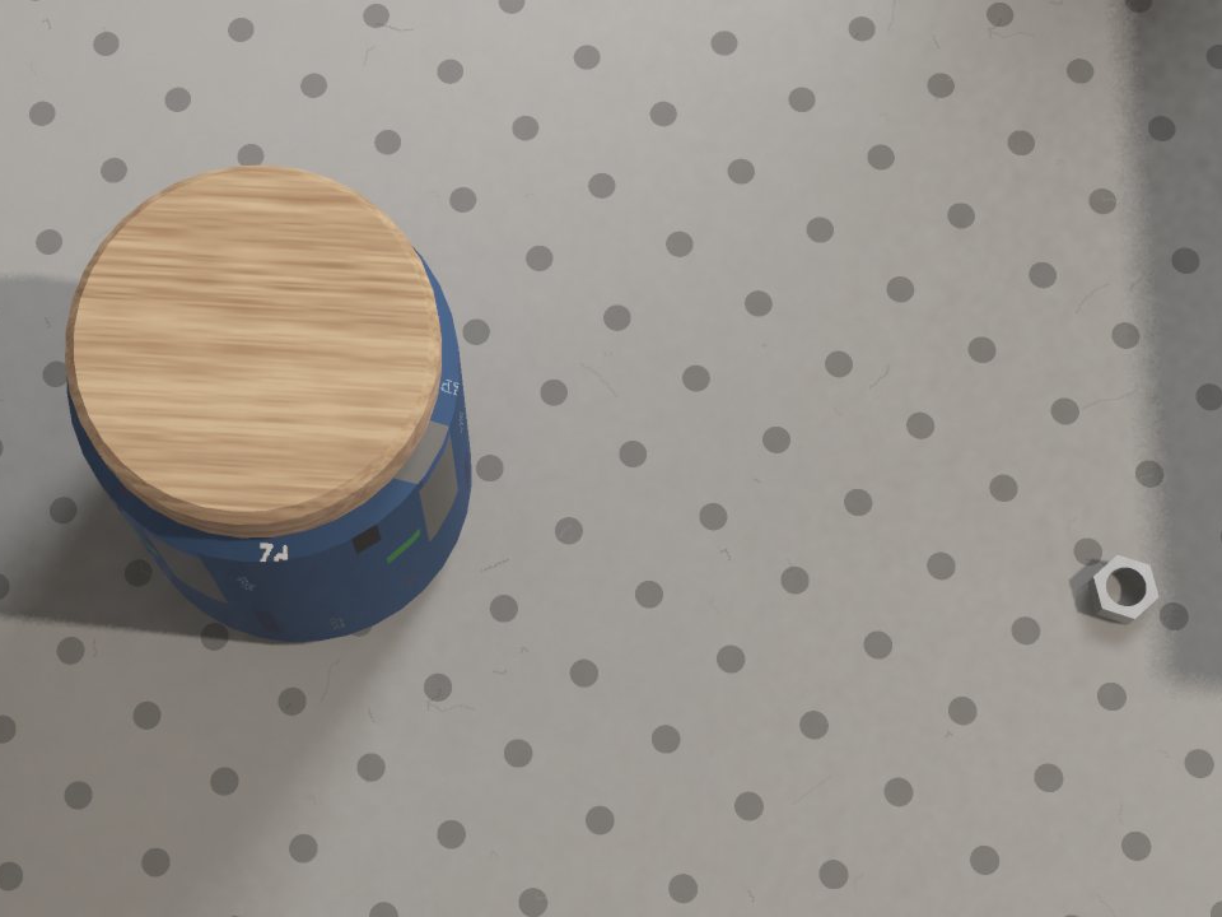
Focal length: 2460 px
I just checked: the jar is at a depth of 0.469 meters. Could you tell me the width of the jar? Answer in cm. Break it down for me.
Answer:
Depth ~ 46.9 cm (given)
Edges: (121, 513), (439, 286)
Size in pixels = sqrt((439 - 121)**2 + (513 - 286)**2) = 391 px
Actual size = depth * size in pixels / focal length = 46.9 * 391 / 2460 = 7.5 cm
